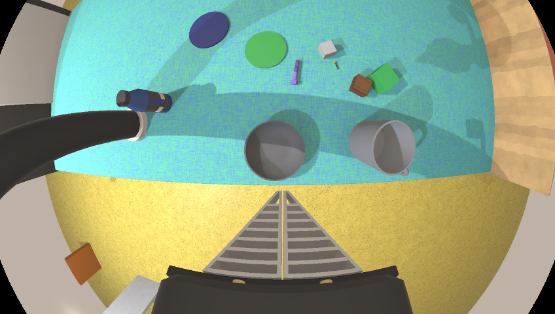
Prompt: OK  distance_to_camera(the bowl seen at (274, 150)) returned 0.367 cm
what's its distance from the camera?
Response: About 0.367 m, going by the photo. Is 0.367 cm a typo?

